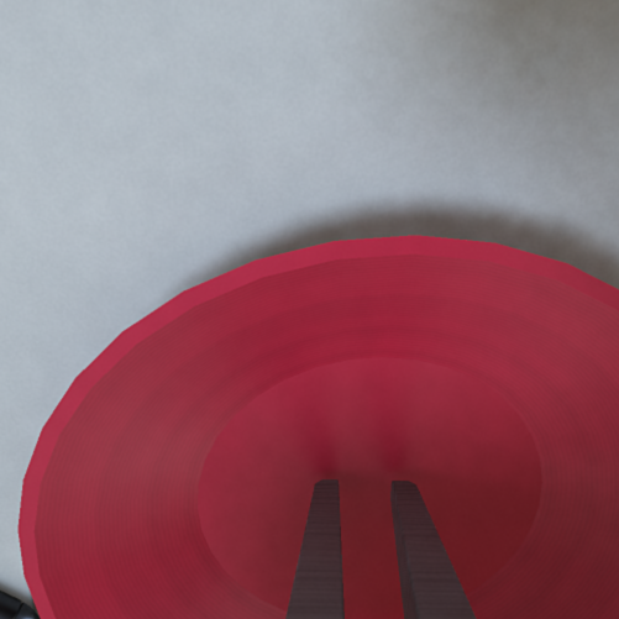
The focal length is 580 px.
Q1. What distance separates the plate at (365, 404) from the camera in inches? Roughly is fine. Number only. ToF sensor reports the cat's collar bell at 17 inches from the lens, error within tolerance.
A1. 5

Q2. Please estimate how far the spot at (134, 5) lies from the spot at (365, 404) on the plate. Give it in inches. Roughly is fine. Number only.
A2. 3

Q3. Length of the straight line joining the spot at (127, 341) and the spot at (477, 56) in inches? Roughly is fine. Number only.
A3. 3

